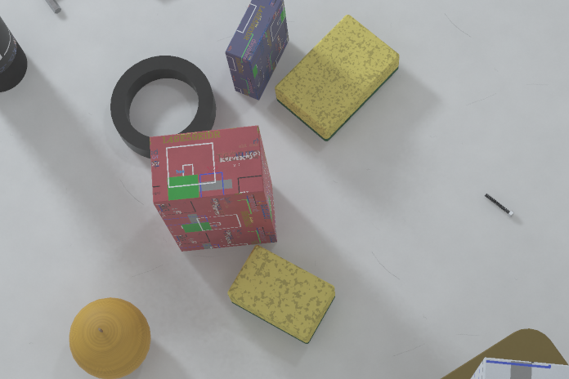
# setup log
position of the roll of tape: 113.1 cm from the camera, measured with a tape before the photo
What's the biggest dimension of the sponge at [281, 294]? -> approx. 8.8 cm
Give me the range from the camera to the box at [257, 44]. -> approx. 104.2 cm
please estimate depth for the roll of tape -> 113.1 cm
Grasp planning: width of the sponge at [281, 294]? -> approx. 5.8 cm
